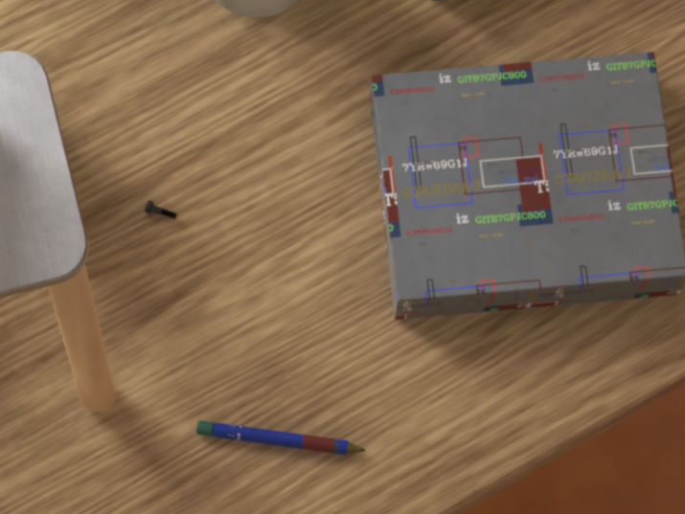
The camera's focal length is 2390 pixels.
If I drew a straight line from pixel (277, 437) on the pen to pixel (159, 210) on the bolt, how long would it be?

Approx. 15 cm

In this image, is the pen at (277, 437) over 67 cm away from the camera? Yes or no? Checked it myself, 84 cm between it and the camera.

Yes

